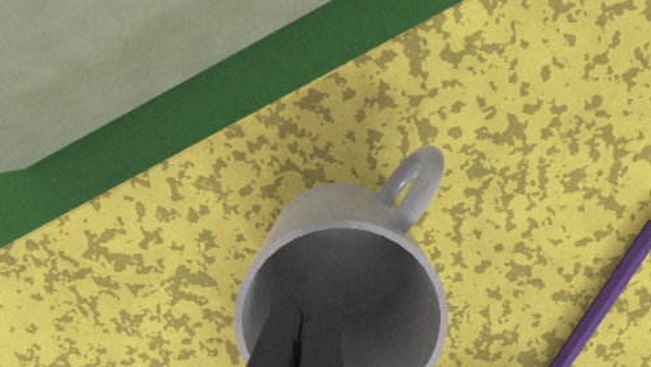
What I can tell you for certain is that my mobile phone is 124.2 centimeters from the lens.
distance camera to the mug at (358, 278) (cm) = 23.3
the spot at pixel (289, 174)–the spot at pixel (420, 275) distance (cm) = 9
